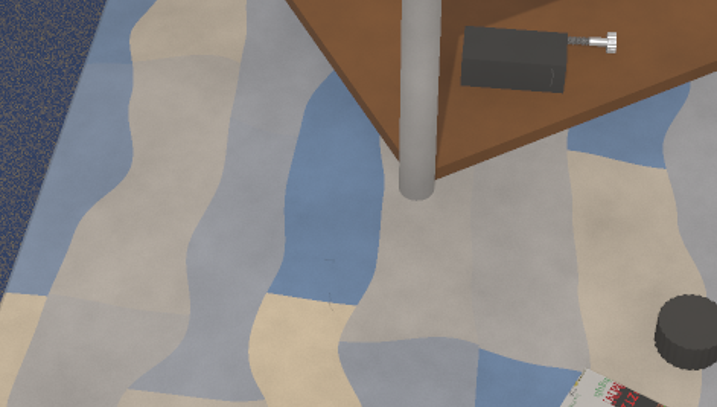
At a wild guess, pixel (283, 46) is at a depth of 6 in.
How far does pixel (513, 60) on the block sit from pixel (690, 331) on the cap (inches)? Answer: 7.5
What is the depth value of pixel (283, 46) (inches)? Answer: 38.7
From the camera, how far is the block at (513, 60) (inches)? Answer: 36.6
